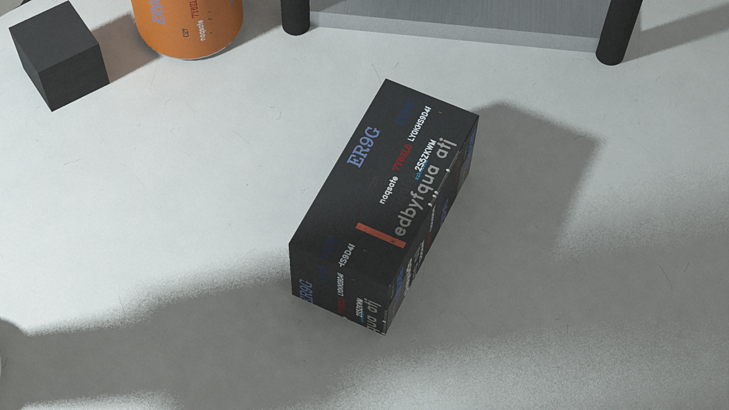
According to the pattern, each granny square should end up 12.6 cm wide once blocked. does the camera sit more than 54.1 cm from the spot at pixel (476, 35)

yep

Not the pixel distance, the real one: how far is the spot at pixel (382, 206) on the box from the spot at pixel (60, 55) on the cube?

23.9 cm

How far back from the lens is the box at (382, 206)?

68.1 cm

